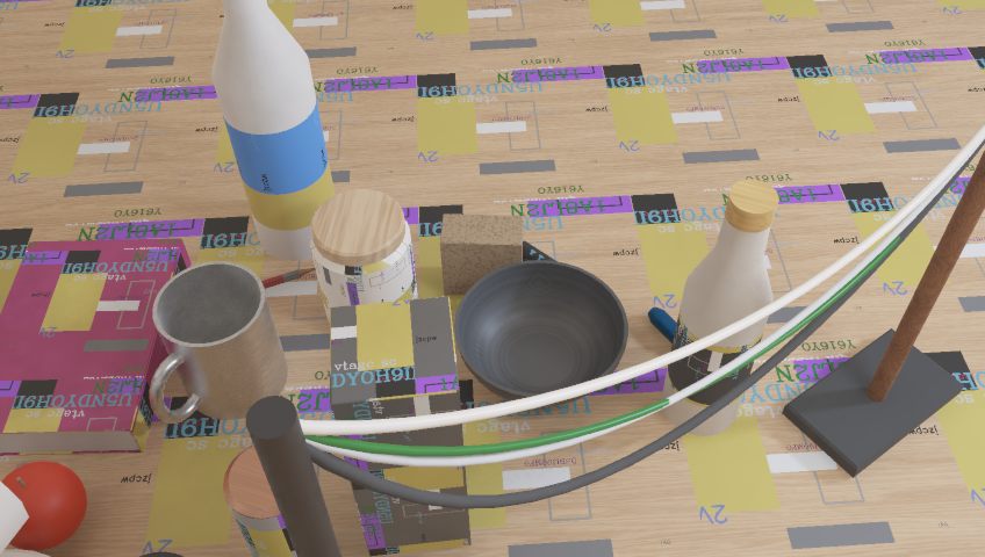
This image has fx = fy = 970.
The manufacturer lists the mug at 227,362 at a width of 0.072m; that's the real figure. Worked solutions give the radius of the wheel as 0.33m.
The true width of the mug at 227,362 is 0.072m.
